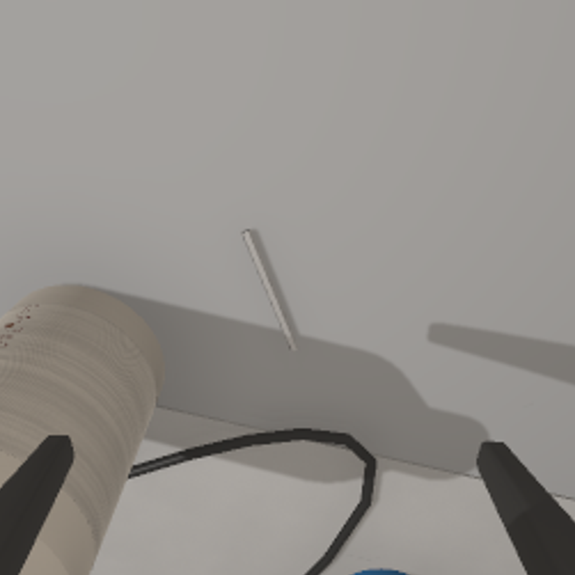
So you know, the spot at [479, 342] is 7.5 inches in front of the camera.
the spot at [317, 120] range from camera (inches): 6.5
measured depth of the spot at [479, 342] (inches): 7.5
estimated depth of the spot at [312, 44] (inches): 6.2
